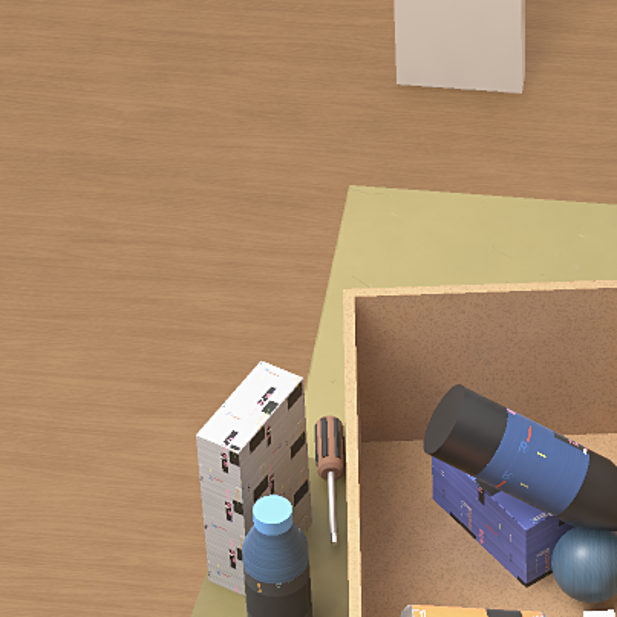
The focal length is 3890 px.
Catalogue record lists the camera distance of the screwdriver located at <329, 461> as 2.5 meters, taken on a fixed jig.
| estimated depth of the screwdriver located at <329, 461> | 2.5 meters |
